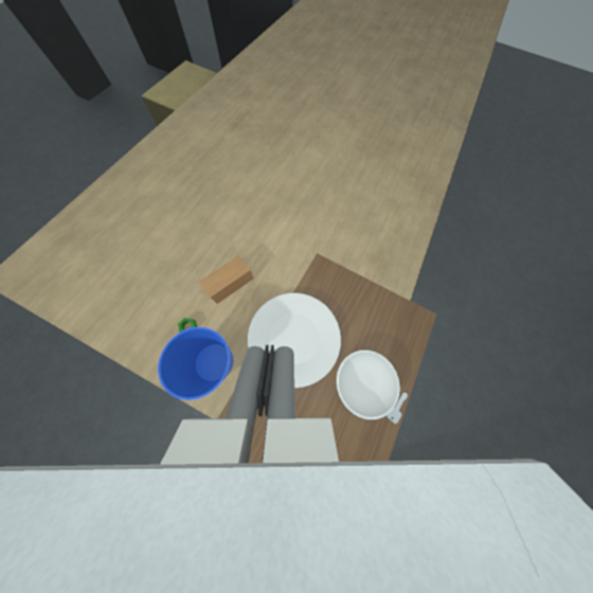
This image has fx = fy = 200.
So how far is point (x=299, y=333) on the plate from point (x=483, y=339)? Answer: 152.7 cm
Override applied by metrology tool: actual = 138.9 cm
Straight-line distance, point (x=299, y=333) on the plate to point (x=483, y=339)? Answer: 138.9 cm
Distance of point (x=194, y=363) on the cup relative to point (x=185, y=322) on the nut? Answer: 6.6 cm
